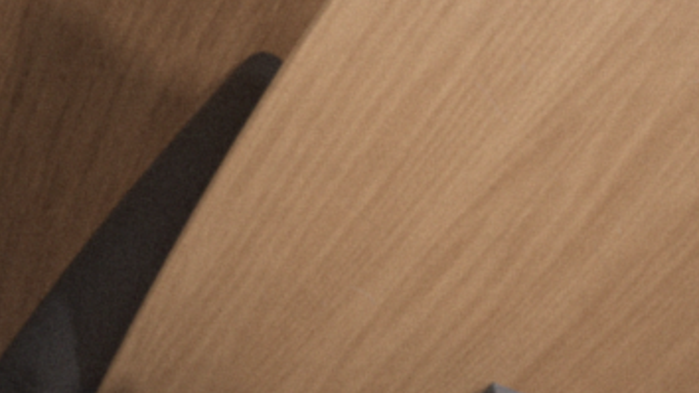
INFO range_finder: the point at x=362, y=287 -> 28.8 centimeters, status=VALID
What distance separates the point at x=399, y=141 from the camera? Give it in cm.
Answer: 25.1
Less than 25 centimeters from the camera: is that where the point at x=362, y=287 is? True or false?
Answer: false
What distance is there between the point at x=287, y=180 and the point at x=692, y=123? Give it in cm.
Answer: 19.5
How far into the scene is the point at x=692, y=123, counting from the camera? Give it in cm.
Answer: 23.8
